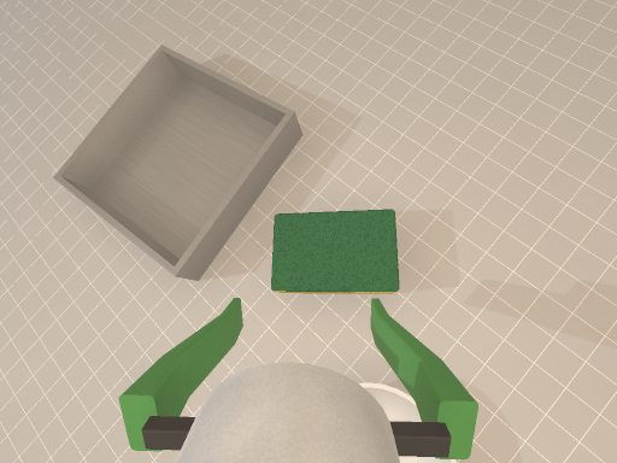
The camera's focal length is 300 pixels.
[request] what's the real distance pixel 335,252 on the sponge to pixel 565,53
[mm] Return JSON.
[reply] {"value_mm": 276}
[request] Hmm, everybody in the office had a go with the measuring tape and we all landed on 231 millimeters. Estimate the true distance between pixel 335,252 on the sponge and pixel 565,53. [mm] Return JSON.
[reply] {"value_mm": 231}
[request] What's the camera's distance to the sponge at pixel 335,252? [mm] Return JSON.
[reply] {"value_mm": 195}
